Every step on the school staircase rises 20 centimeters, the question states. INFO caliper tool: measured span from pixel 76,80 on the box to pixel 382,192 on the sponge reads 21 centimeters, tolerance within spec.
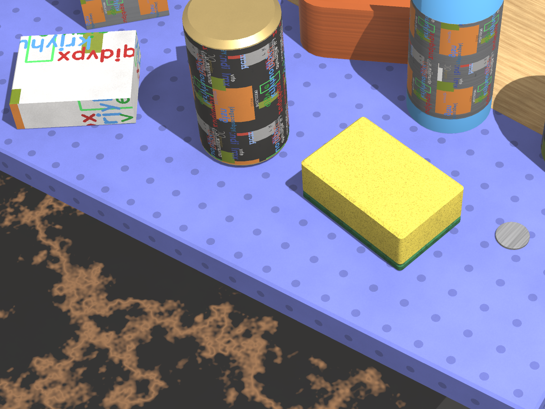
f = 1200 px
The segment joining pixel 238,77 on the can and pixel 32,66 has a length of 16.1 centimeters.
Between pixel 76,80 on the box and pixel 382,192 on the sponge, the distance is 21 centimeters.
